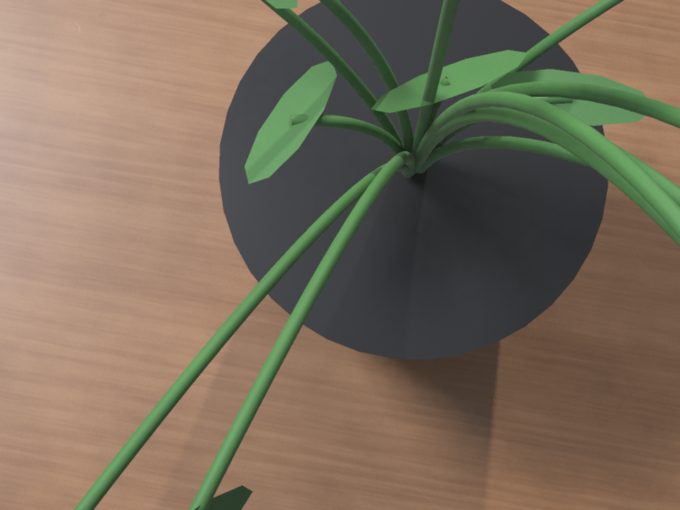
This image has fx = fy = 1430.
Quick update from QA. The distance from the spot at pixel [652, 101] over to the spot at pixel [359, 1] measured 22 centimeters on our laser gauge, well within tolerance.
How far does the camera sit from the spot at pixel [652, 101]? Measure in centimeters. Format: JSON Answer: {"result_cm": 26.3}
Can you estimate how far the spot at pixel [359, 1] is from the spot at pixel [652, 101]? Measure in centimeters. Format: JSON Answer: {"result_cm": 22}
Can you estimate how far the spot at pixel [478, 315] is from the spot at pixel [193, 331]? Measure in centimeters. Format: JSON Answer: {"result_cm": 15.3}
